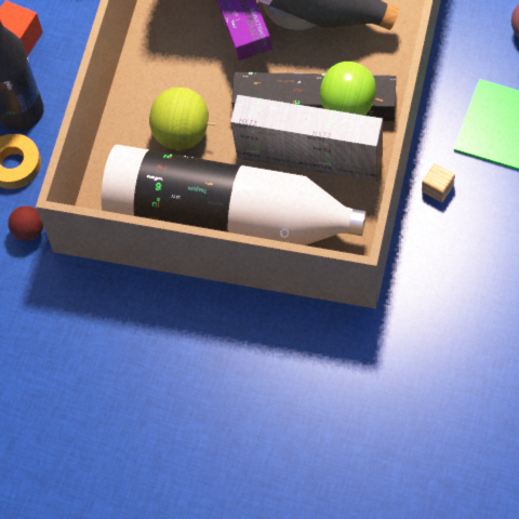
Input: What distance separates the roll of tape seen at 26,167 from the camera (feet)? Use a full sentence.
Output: Seen from the camera, the roll of tape seen at 26,167 lies at a depth of 6.7 ft.
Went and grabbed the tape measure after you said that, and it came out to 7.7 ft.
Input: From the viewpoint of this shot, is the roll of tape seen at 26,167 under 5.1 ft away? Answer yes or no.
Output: no
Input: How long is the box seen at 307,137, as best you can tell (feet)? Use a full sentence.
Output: Along its longest axis, the box seen at 307,137 measures 0.7 ft.
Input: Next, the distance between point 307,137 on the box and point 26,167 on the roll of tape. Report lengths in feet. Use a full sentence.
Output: Point 307,137 on the box and point 26,167 on the roll of tape are 1.3 ft apart.
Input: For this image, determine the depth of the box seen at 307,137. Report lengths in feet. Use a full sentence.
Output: The z-distance from the camera to the box seen at 307,137 is 7.4 ft.
